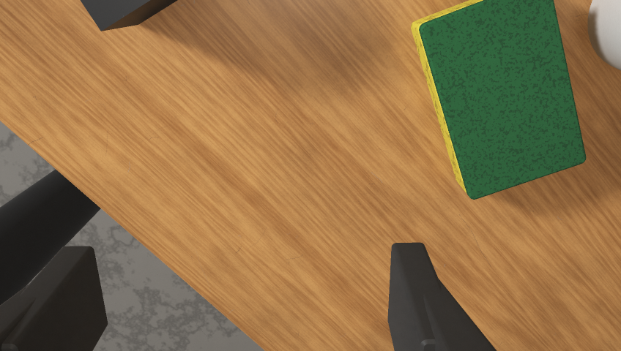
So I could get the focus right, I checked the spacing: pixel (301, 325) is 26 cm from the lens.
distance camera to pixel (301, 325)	26 cm
